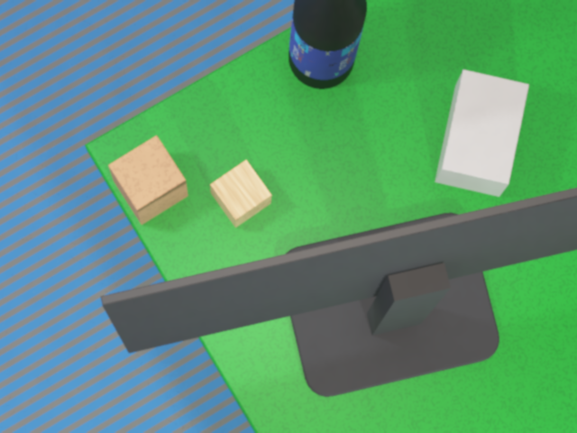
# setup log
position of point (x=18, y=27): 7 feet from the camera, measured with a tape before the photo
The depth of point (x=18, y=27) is 7 feet.
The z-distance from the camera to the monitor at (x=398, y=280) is 4 feet.
